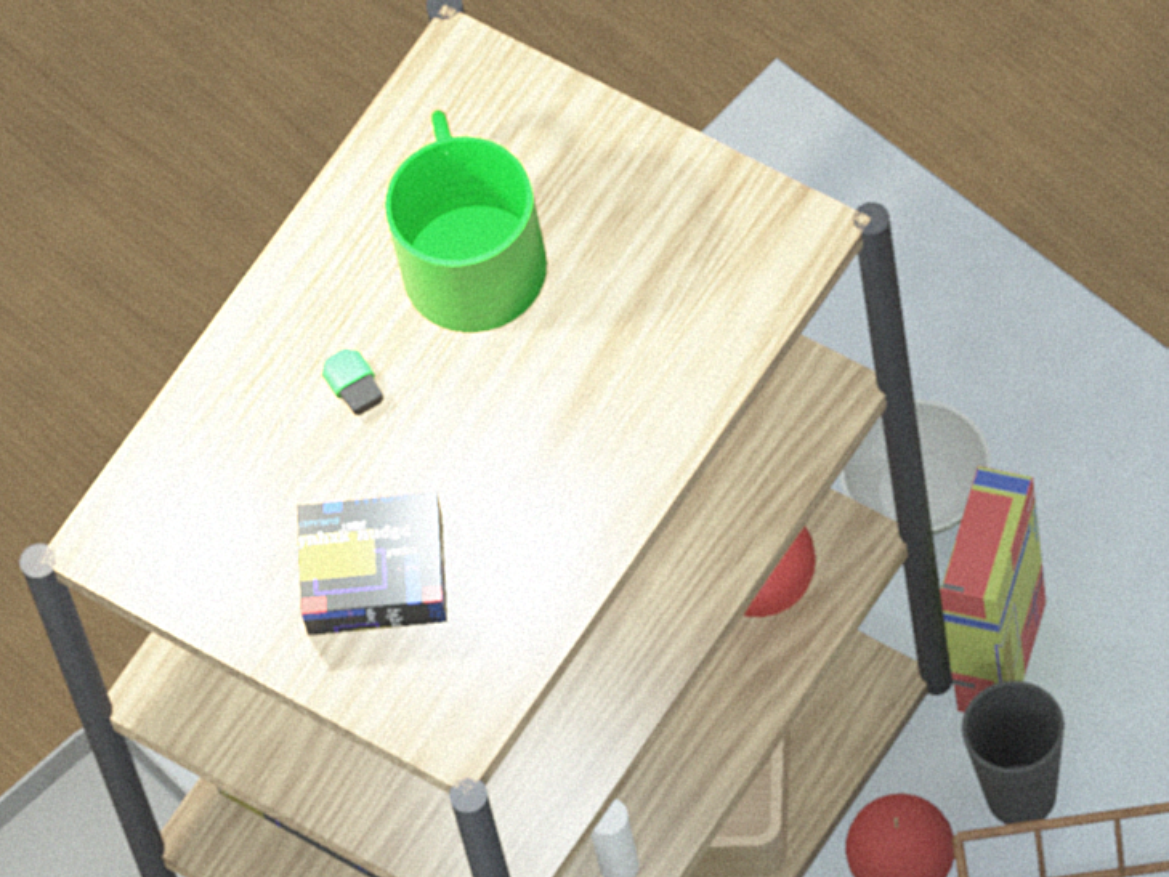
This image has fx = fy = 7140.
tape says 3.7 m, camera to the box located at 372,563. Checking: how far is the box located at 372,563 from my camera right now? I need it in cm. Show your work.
Depth = 370.0 cm (given)
Answer: 370.0 cm
